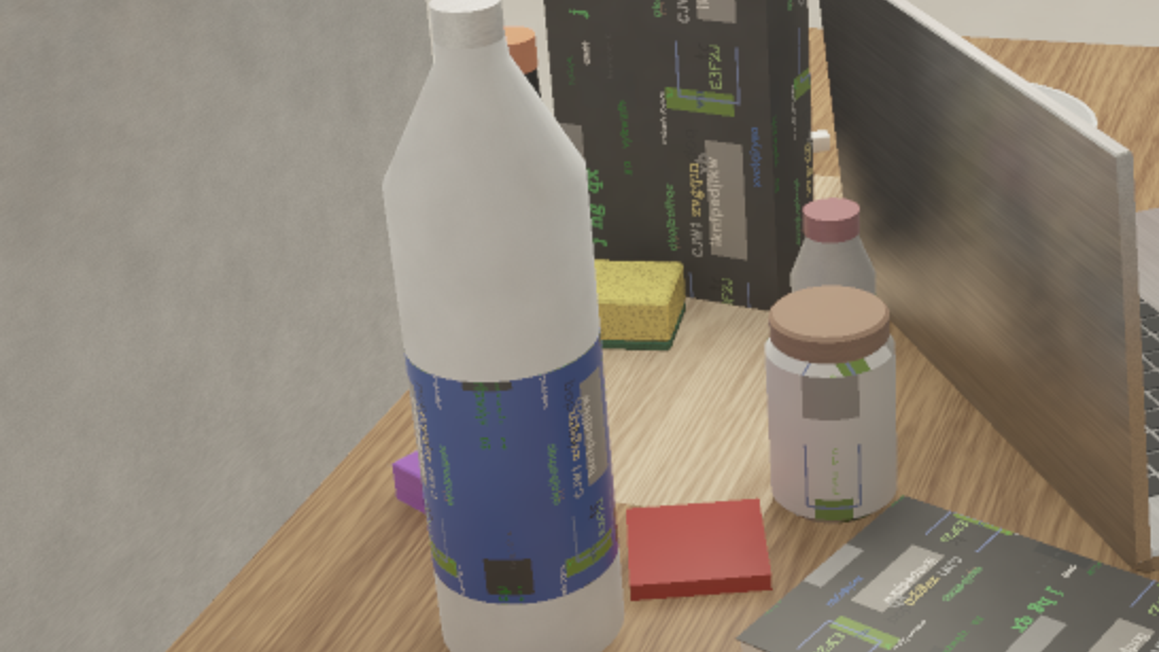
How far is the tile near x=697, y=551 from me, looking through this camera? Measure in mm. approx. 979 millimeters
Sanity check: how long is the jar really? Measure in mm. approx. 118 millimeters
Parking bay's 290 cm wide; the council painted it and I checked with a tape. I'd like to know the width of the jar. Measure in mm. approx. 63 millimeters
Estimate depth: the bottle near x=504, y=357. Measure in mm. approx. 840 millimeters
